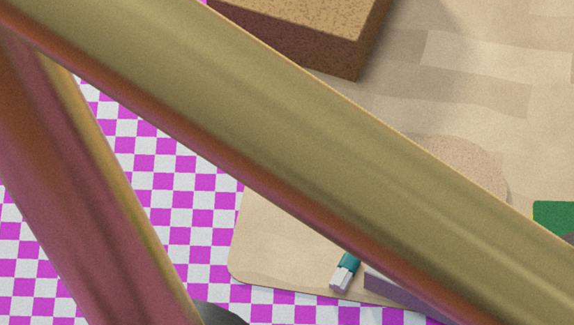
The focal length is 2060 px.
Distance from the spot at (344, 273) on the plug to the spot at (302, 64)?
0.188m
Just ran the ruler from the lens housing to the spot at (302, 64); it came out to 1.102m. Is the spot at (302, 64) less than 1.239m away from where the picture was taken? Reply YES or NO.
YES
